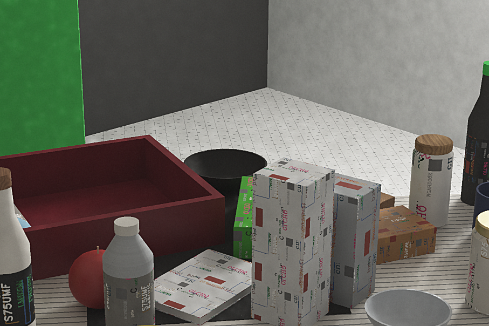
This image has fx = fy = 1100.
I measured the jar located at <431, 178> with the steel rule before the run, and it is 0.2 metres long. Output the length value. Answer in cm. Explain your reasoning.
Real span ≈ 20.0 cm (as stated)
Answer: 20.0 cm
